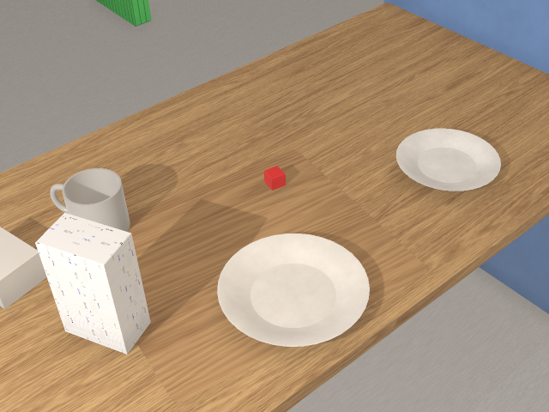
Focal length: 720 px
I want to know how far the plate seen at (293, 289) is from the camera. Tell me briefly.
Roughly 104.3 centimetres.
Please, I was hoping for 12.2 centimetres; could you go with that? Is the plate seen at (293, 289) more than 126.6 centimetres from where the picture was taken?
no
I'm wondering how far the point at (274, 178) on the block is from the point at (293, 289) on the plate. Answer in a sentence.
My estimate is 23.2 centimetres.
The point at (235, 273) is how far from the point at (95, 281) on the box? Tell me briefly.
Estimated: 23.4 centimetres.
